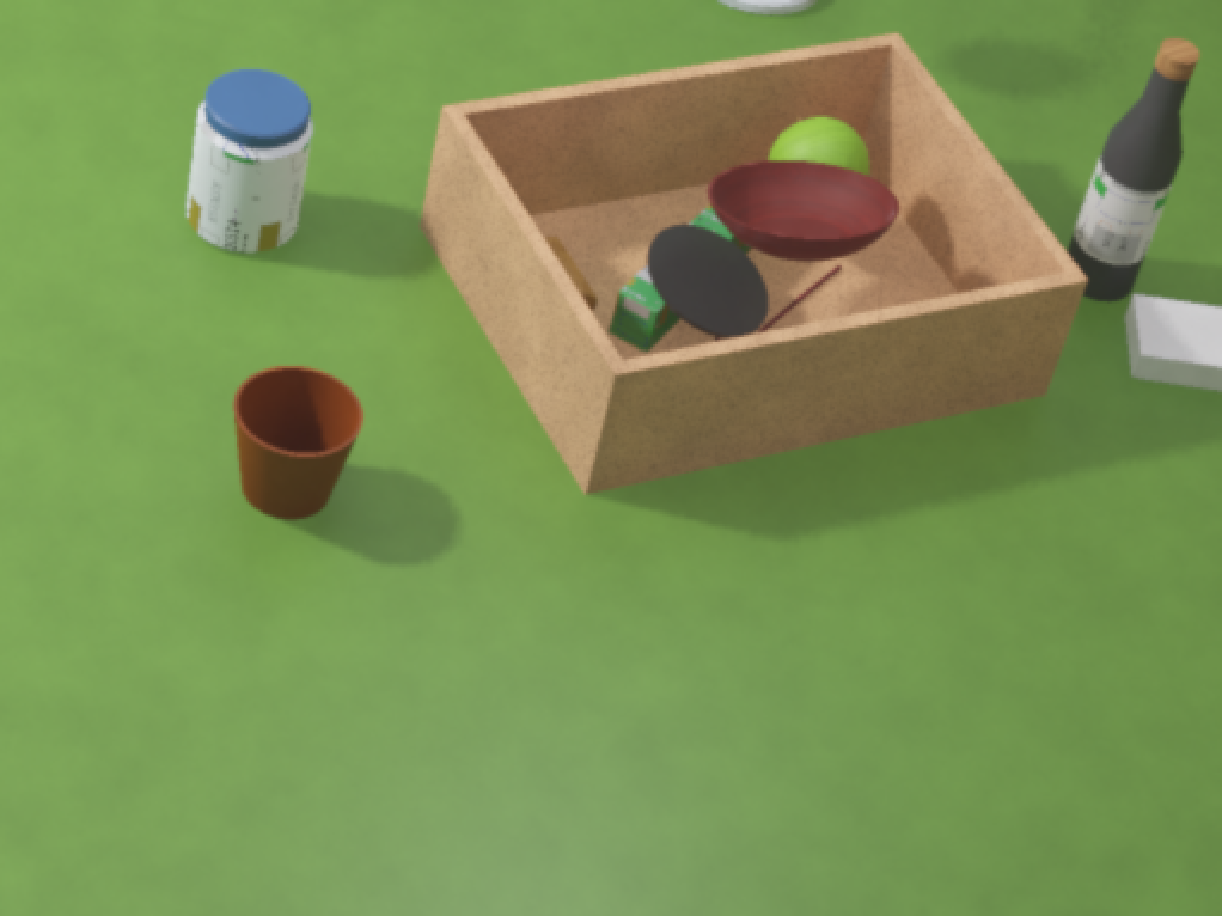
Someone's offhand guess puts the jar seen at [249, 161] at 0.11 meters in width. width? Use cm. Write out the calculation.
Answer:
Distance from the camera ≈ 270.2 cm
Opposite edges: (195, 152), (304, 168)
Span in the image = √((304 - 195)² + (168 - 152)²) = 110 px
Focal length ≈ 3650 px
Physical span = distance from the camera × span in the image / focal length = 270.2 × 110 / 3650 = 8.1 cm
